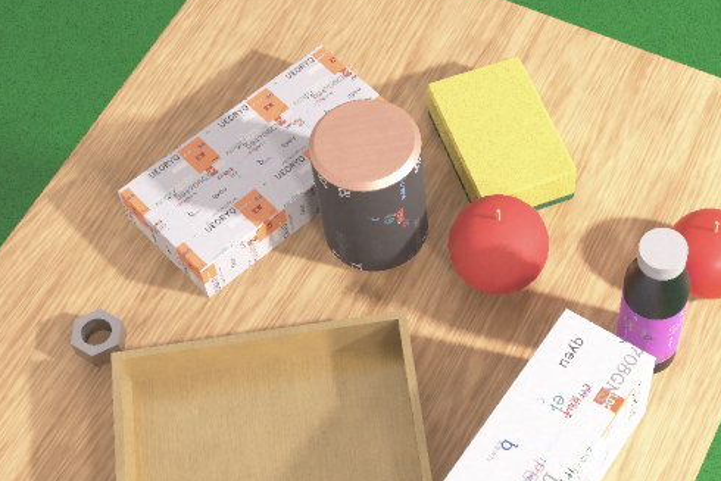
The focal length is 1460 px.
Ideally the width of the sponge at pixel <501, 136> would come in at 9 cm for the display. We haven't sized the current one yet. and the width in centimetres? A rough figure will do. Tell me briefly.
Probably around 8 cm.
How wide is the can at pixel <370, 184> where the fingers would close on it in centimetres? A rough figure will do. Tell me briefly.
It's about 7 cm across.
